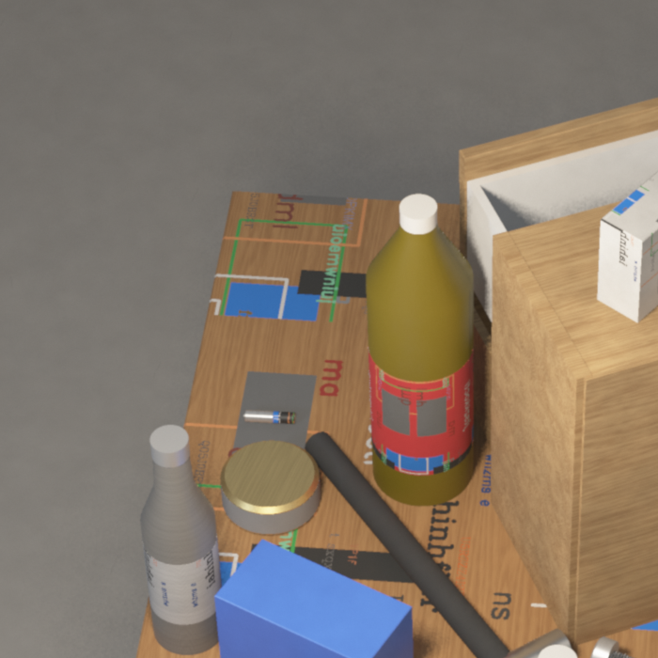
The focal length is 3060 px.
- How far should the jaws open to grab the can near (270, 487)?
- My estimate is 0.08 m.
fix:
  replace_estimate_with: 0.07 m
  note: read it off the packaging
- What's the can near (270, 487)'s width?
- 0.07 m
